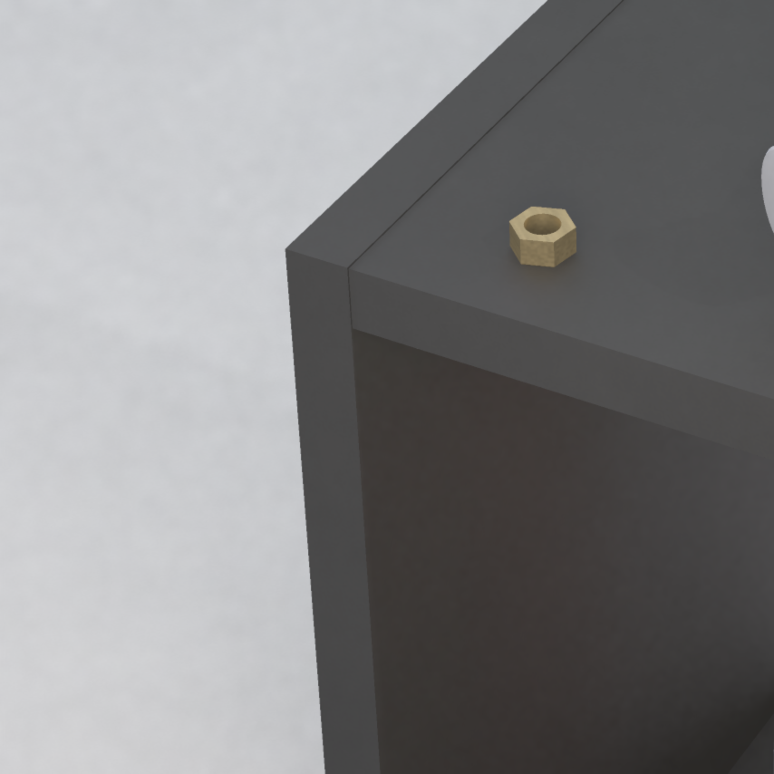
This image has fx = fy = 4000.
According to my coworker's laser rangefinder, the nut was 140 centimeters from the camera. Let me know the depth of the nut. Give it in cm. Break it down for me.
Depth = 140.0 cm (your figure)
There's nothing to calculate: the depth is 140.0 cm.
